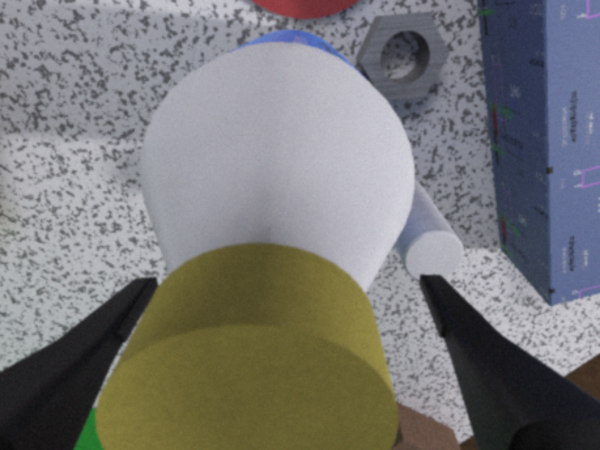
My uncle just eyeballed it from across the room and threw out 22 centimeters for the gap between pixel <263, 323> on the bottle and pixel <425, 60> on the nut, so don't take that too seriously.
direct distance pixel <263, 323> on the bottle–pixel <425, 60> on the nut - 19 centimeters.
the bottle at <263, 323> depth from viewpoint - 3 centimeters.
